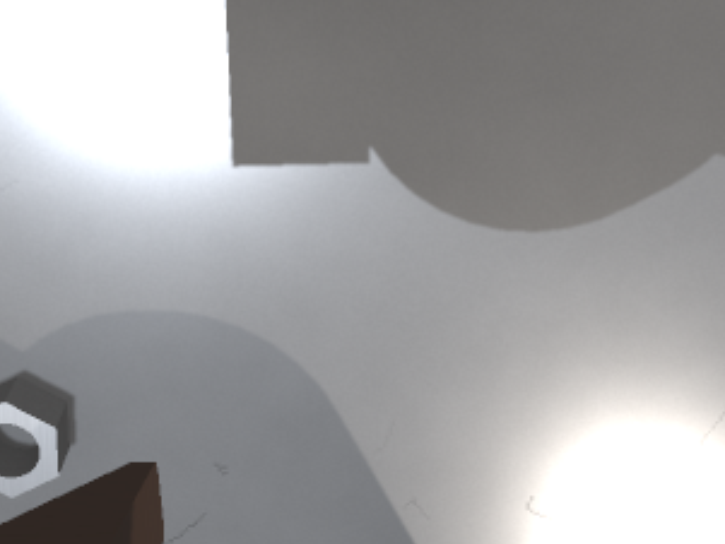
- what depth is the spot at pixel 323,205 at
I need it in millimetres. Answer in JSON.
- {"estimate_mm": 205}
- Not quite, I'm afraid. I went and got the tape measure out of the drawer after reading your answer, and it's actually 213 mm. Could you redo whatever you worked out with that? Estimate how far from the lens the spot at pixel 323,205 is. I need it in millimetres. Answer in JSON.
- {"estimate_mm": 213}
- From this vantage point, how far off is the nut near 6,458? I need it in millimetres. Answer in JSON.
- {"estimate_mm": 229}
